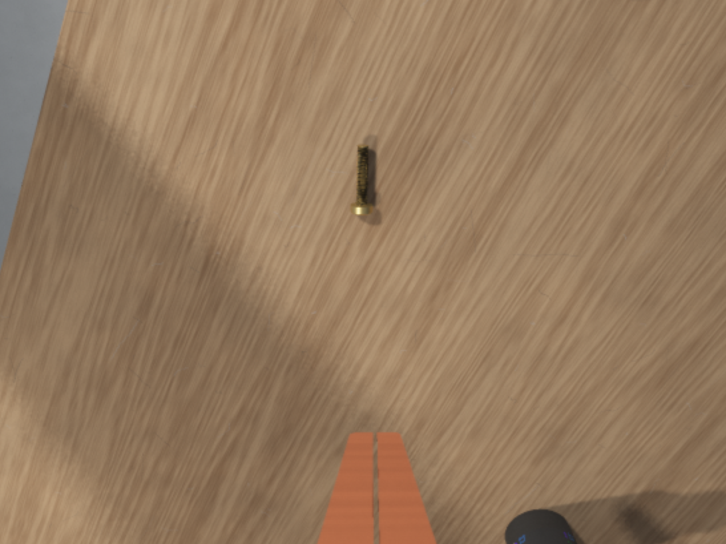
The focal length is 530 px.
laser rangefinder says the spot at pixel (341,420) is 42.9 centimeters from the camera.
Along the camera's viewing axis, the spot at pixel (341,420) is 42.9 centimeters out.
